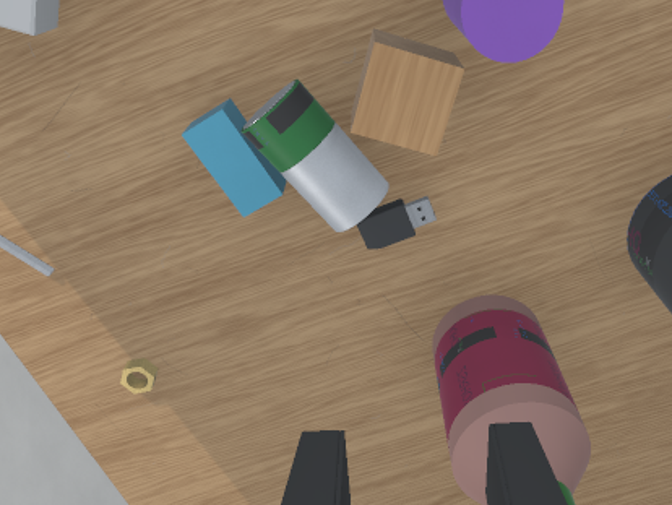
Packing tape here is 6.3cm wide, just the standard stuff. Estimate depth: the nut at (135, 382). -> Roughly 38.2cm.
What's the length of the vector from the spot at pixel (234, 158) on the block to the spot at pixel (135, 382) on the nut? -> Close to 14.7cm.
